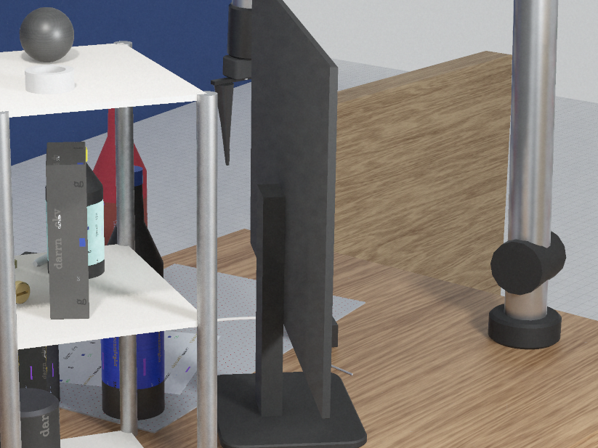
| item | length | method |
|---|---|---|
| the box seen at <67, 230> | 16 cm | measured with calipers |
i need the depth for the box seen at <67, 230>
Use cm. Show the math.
Real span ≈ 16.0 cm (your figure)
Opposite edges: (65, 142), (69, 319)
Apparent span = √((69 - 65)² + (319 - 142)²) = 177 px
Focal length ≈ 1750 px
Distance = focal length × real span / apparent span = 1750 × 16.0 / 177 = 158.2 cm
